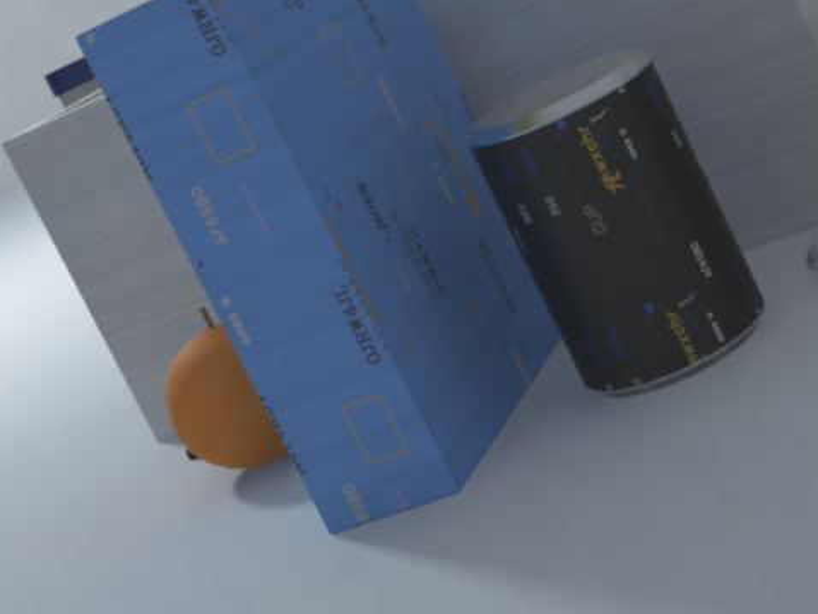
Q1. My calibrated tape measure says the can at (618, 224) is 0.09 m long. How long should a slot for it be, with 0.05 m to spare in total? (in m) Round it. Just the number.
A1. 0.14

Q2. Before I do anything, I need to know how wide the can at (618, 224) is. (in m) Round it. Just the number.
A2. 0.05

